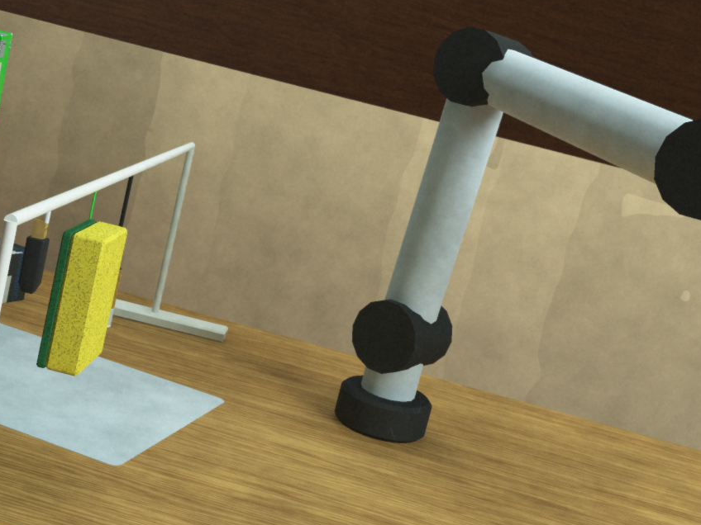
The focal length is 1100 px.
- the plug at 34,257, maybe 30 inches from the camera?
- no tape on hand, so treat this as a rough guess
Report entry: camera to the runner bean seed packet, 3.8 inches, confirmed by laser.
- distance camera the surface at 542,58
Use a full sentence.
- The distance between the lens and the surface at 542,58 is 192 inches.
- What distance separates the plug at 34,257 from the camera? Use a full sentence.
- Seen from the camera, the plug at 34,257 lies at a depth of 26.7 inches.
